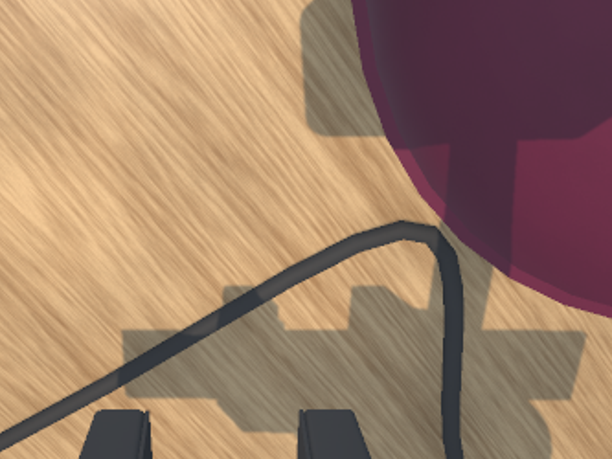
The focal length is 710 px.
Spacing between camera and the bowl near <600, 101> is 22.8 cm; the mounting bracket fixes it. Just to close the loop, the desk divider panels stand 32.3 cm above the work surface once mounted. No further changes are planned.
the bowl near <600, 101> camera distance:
22.8 cm
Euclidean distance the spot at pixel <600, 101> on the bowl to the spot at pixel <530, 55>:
2.7 cm
